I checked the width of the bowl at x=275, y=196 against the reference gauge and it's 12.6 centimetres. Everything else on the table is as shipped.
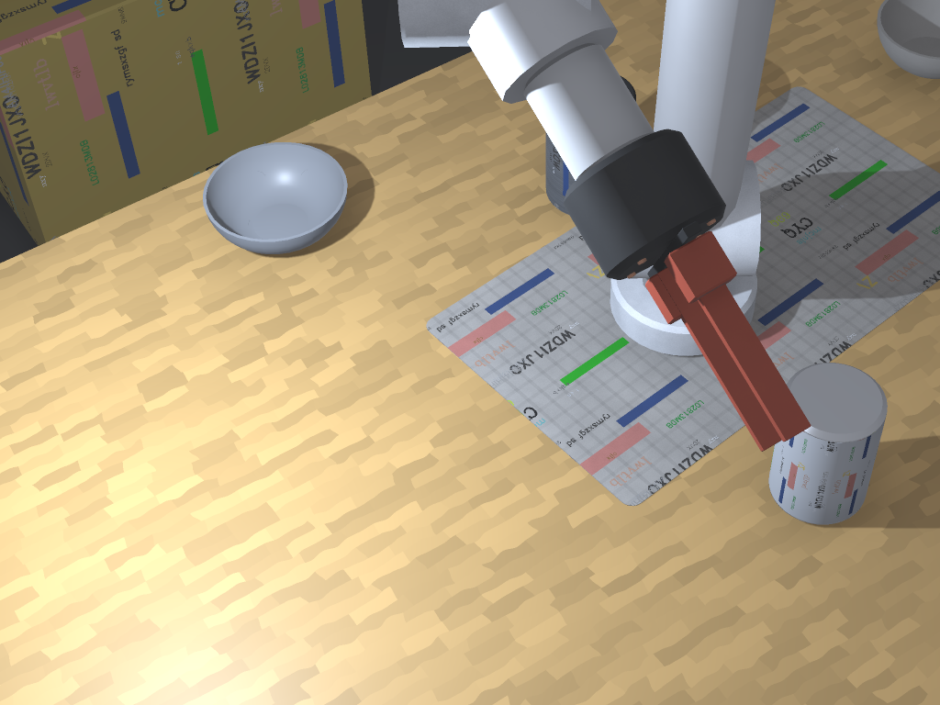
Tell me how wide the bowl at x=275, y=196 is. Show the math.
Physical size ≈ 12.6 cm (from the question)
No estimate is needed, so the answer is 12.6 cm.
